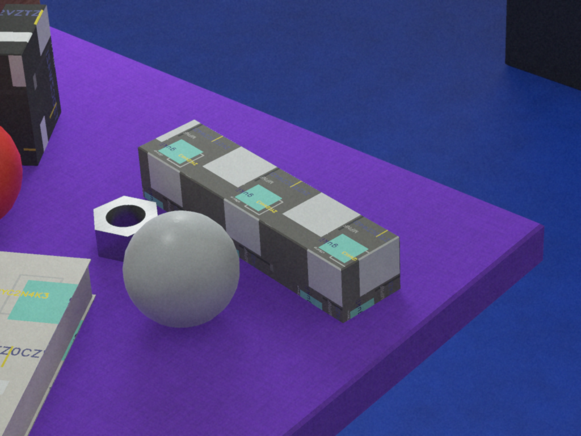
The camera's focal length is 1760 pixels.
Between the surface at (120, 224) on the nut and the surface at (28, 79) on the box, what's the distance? about 120 millimetres
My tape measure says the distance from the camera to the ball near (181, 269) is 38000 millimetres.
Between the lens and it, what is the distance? That 38000 millimetres doesn't fit this picture. I'd estimate 971 millimetres.
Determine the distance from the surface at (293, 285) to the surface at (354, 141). about 1506 millimetres
